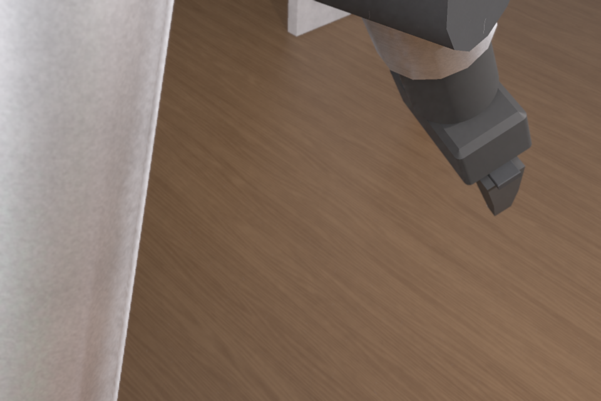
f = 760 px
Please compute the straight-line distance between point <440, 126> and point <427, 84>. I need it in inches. 1.8 in.
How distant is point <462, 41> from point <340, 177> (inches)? 69.3 in.
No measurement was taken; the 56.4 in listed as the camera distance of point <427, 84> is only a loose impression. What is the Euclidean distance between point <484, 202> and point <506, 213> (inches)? 2.6 in.
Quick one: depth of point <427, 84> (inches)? 15.1 in.
